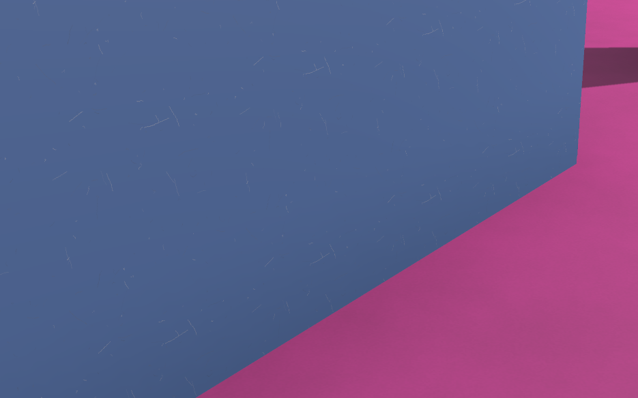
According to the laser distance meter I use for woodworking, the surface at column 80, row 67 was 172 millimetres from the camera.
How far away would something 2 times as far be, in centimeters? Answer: 34.4
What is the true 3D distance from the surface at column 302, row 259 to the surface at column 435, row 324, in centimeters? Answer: 3.6
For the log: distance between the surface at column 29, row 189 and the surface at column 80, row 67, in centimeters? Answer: 2.2
